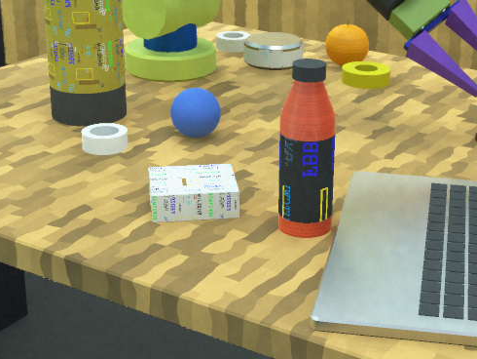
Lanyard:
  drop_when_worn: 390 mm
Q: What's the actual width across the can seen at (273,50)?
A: approximately 82 mm
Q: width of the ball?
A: approximately 55 mm
